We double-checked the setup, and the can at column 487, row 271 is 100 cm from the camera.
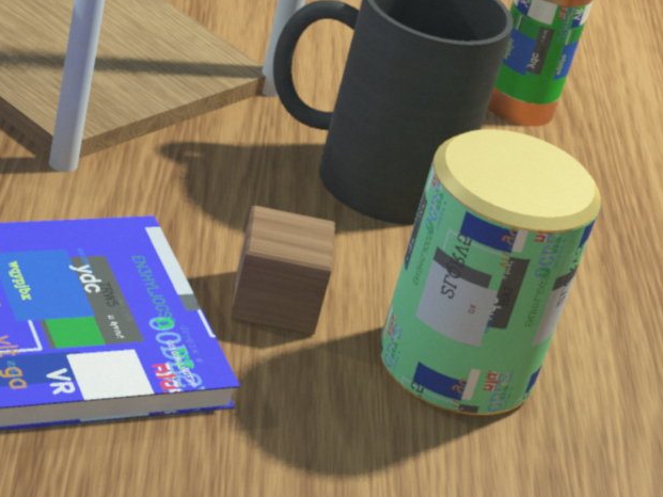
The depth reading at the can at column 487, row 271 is 100 cm.
